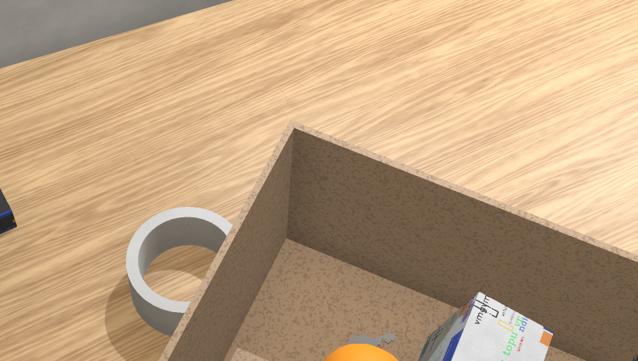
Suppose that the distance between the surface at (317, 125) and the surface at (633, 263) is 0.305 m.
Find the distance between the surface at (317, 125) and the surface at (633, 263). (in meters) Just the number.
0.305
